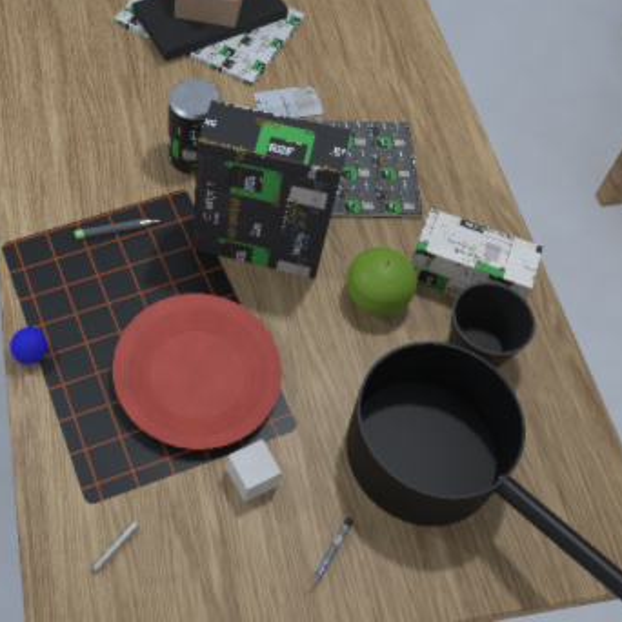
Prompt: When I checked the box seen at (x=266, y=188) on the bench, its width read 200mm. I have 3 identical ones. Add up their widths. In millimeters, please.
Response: 600

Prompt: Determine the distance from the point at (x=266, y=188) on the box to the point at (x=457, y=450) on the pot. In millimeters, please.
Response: 461

